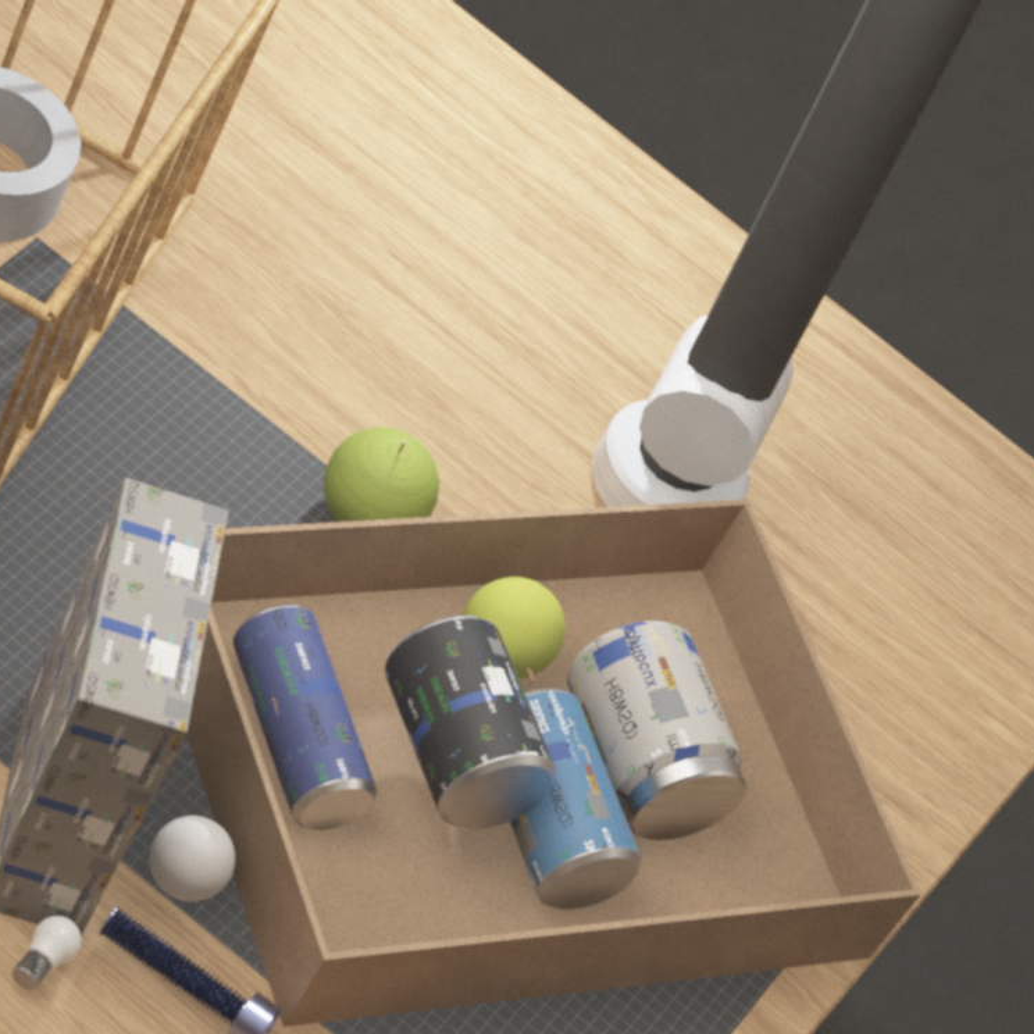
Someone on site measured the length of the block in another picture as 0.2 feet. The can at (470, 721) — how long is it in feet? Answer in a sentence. The longest visible dimension of the can at (470, 721) is 0.4 feet.
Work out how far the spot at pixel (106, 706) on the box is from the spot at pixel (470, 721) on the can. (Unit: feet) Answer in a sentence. Going straight from the spot at pixel (106, 706) on the box to the spot at pixel (470, 721) on the can covers 1 foot.
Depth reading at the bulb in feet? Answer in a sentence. Seen from the camera, the bulb lies at a depth of 7.2 feet.
